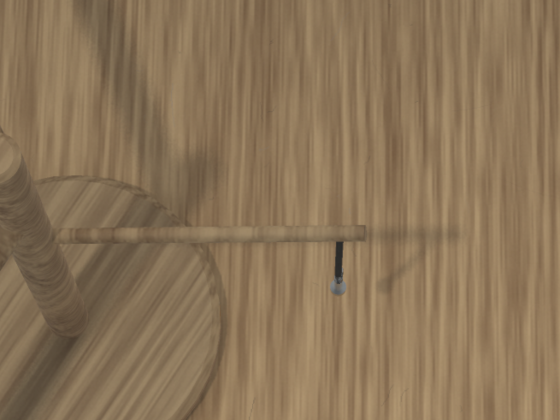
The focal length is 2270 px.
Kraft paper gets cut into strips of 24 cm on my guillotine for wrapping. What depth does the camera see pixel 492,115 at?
89.8 cm

